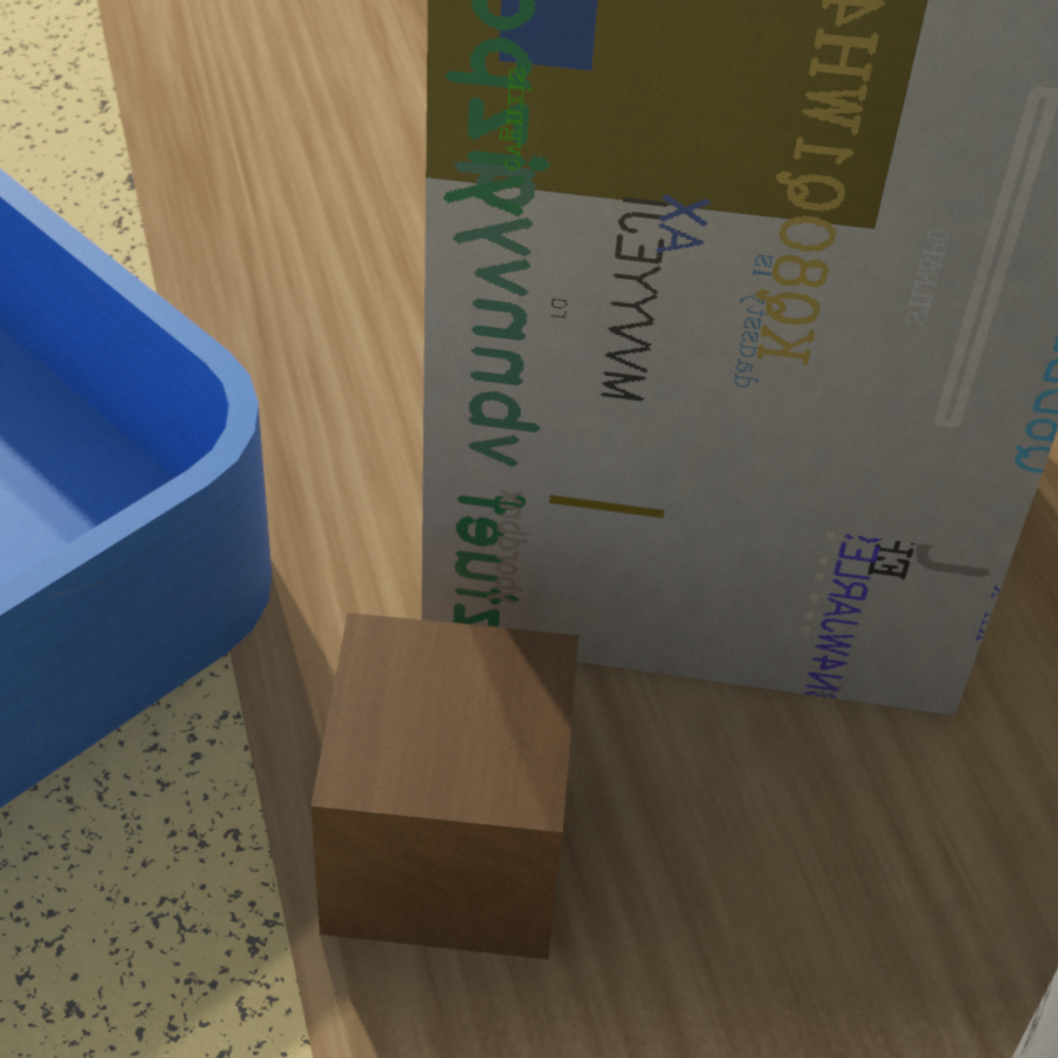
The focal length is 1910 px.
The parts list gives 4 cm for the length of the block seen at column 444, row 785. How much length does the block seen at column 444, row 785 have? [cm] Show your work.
True size = 4.0 cm (given)
Answer: 4.0 cm
